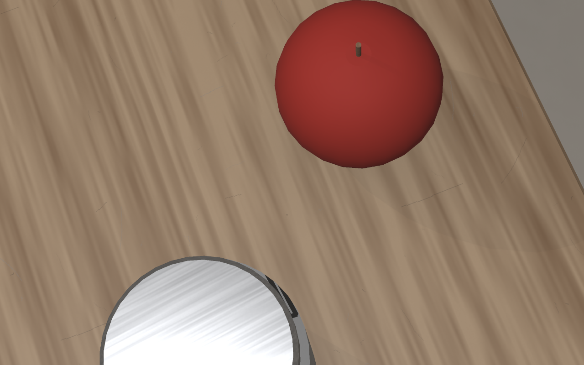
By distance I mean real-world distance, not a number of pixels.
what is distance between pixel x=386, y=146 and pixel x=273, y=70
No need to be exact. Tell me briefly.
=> From pixel x=386, y=146 to pixel x=273, y=70 it is 4 inches.
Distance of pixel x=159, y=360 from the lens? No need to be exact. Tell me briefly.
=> Pixel x=159, y=360 sits 16 inches from the camera.
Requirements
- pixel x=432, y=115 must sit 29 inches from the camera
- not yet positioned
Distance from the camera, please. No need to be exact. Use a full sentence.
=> Seen from the camera, pixel x=432, y=115 lies at a depth of 20 inches.
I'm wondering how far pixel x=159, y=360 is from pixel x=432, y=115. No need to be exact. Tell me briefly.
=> Going straight from pixel x=432, y=115 to pixel x=159, y=360 covers 7 inches.
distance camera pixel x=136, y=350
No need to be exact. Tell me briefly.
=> The depth of pixel x=136, y=350 is 16 inches.
